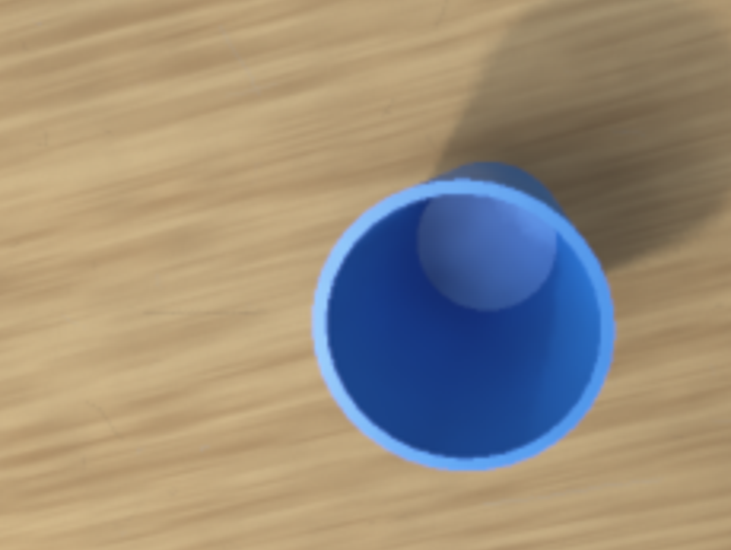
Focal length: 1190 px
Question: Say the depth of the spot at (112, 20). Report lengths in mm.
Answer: It's about 359 millimeters away.

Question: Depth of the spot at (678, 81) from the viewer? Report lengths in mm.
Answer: Its depth is about 336 millimeters.

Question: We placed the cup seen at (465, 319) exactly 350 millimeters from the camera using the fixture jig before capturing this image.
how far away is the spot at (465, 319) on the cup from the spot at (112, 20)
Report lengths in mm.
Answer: I get 137 millimeters.

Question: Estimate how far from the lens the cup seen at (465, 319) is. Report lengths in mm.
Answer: You said it's 350 millimeters.

